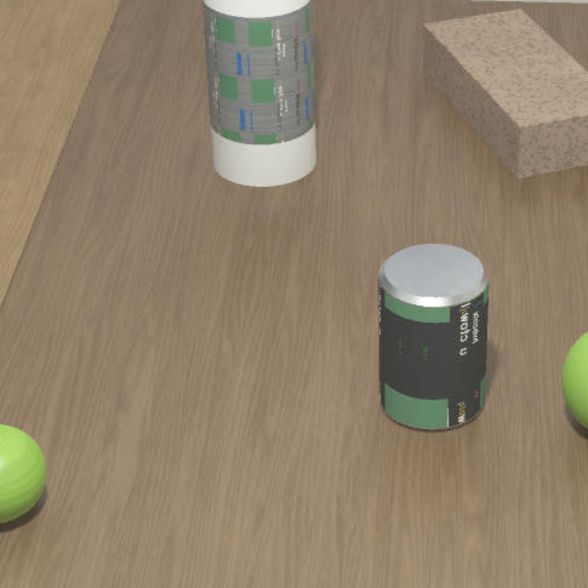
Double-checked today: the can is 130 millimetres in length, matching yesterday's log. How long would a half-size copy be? That comes to 65 millimetres.
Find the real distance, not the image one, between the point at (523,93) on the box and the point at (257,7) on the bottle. The 3D distance between the point at (523,93) on the box and the point at (257,7) on the bottle comes to 264 millimetres.
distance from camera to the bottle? Relative to the camera, the bottle sits at a depth of 1385 millimetres.
